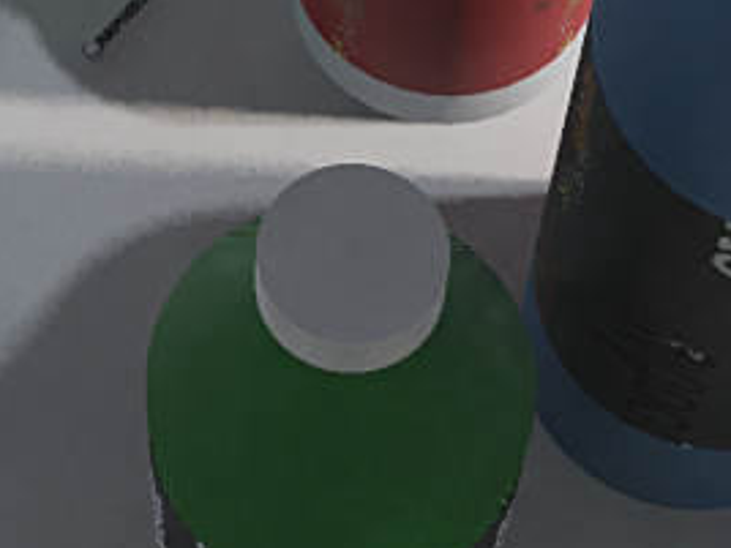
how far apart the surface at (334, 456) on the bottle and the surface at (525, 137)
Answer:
206 mm
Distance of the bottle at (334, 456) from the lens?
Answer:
495 mm
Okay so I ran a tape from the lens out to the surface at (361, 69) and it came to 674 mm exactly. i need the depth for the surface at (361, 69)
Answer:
674 mm
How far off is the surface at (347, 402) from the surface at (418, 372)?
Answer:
12 mm
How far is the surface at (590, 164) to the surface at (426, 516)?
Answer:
78 mm
